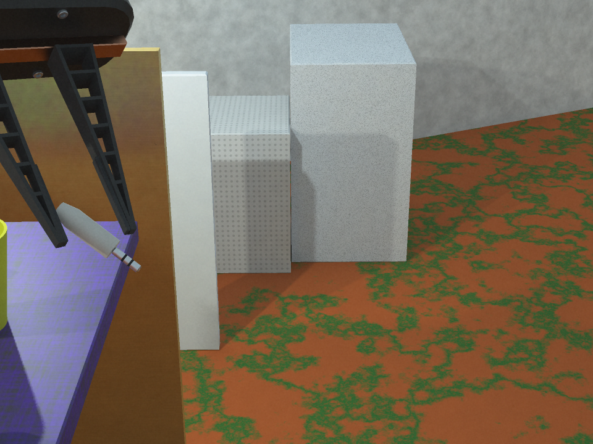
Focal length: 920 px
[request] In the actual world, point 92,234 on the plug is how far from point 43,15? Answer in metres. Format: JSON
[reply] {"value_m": 0.108}
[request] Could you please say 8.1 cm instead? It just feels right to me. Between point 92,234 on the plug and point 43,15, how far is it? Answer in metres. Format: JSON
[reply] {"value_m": 0.108}
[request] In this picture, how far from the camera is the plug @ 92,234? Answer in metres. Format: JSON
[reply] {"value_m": 0.388}
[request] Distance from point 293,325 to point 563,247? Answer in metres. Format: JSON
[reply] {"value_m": 1.055}
